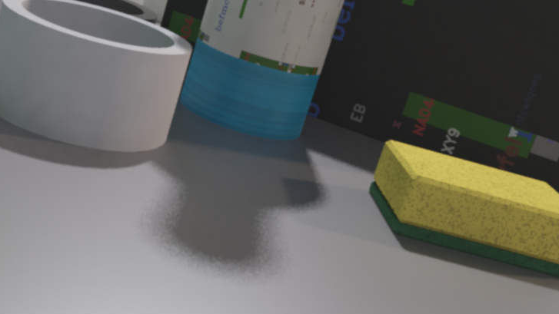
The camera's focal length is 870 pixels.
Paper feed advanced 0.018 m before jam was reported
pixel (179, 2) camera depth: 0.589 m
